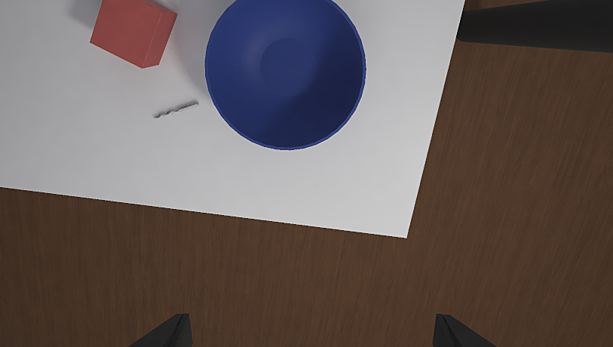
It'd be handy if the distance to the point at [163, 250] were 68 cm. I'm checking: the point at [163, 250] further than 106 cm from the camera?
yes

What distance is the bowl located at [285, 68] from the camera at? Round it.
The bowl located at [285, 68] is at a depth of 43 cm.

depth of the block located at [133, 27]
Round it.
The camera is separated from the block located at [133, 27] by 38 cm.

